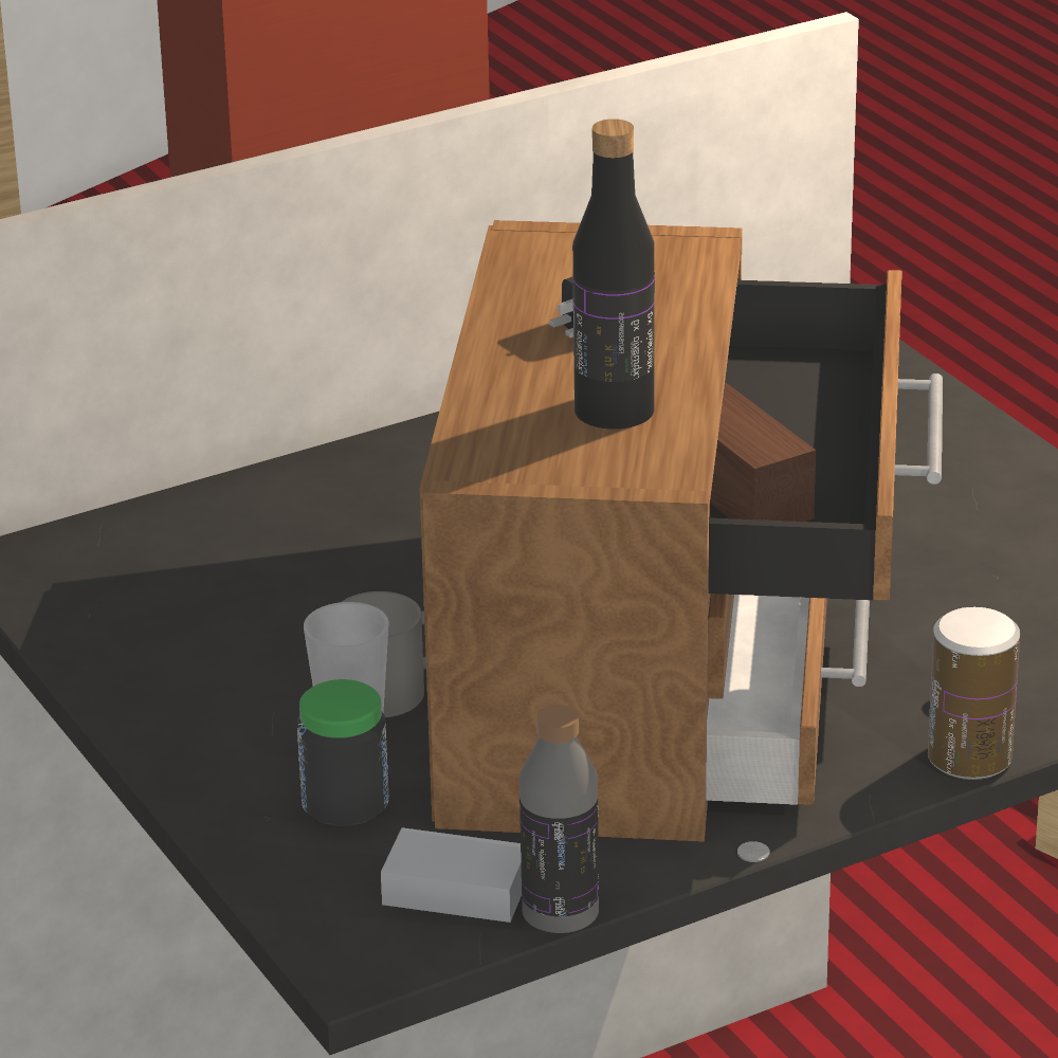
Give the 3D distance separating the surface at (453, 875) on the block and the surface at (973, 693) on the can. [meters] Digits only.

0.43

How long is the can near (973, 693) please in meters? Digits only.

0.13

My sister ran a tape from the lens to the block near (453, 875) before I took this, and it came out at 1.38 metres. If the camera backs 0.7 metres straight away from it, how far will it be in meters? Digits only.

2.08

